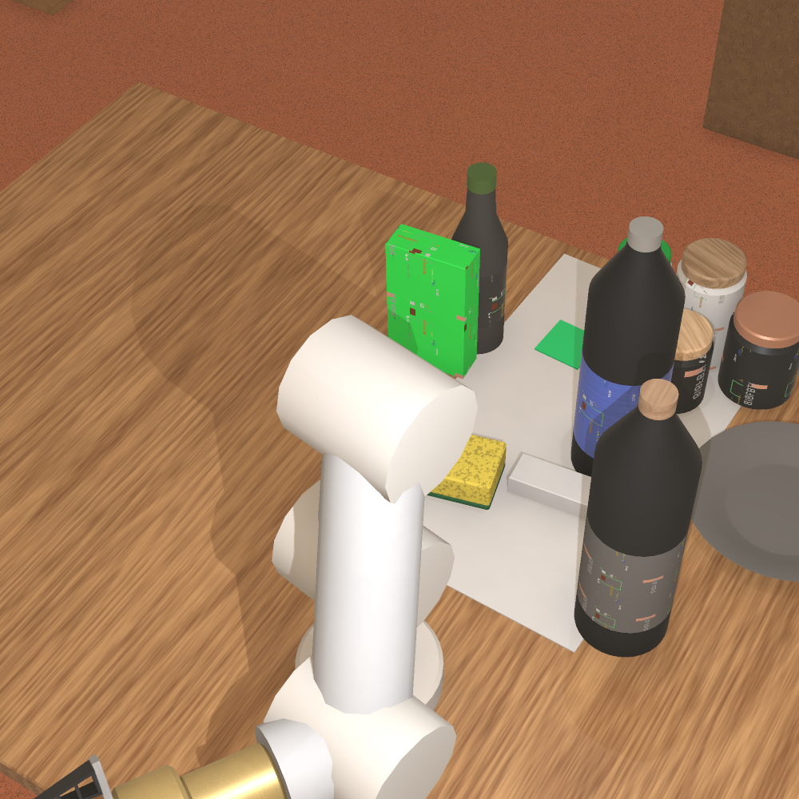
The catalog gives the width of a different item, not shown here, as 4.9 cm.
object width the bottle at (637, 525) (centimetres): 8.5
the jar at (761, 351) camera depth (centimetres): 146.5
